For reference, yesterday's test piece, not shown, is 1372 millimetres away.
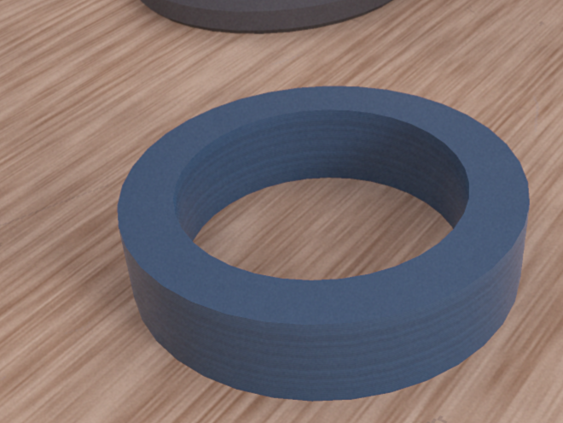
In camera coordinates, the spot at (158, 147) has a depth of 251 millimetres.
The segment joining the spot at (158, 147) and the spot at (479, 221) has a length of 92 millimetres.
